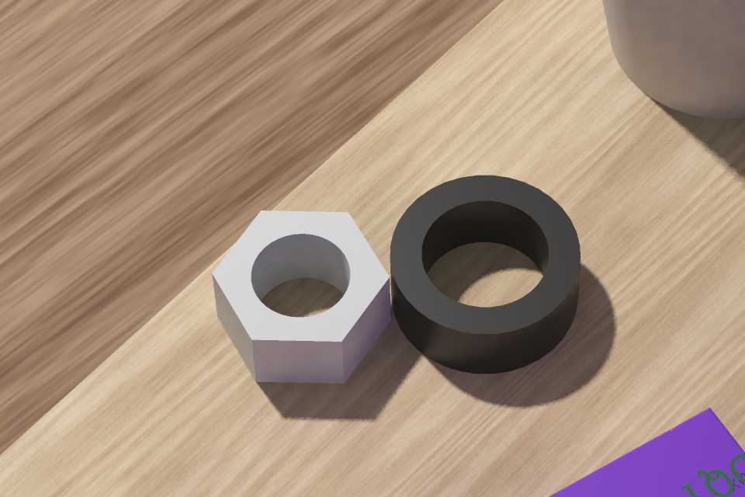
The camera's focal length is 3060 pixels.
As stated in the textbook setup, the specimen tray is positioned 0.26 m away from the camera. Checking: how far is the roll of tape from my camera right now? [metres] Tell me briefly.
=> The distance between the lens and the roll of tape is 0.78 m.
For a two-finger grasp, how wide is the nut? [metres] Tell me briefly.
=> For the nut, the width is 0.04 m.
